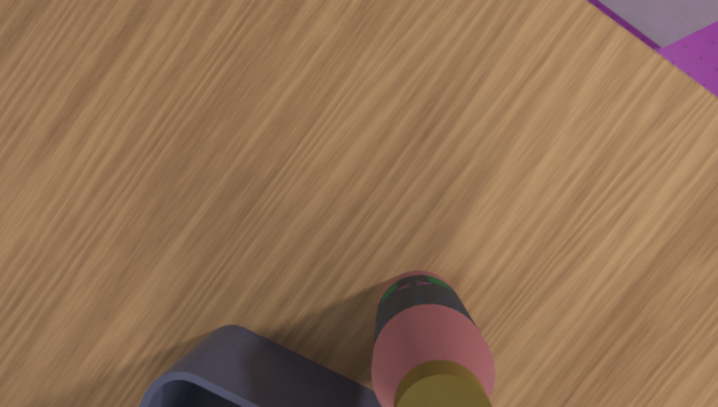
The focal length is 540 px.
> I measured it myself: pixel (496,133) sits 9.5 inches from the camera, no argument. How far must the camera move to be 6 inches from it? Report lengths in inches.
3.5 inches
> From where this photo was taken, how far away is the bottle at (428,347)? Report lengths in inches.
5.9 inches
